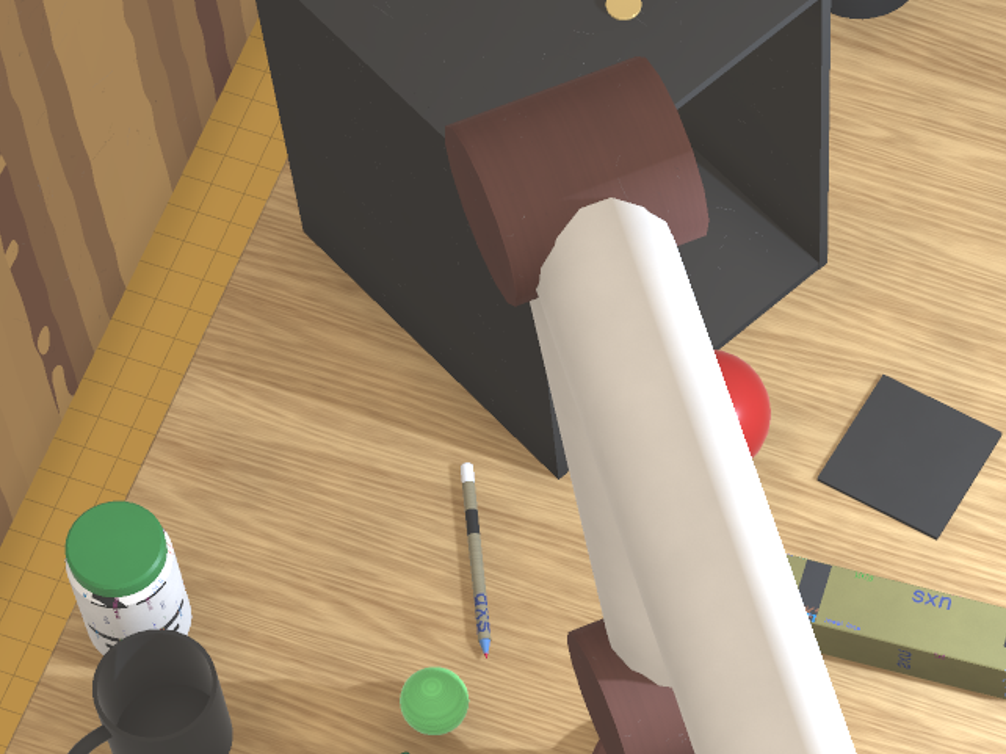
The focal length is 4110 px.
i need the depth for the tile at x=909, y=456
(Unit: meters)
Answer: 2.69 m
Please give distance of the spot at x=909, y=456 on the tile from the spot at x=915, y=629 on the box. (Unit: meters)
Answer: 0.15 m
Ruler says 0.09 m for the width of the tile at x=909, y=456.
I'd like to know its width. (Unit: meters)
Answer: 0.09 m
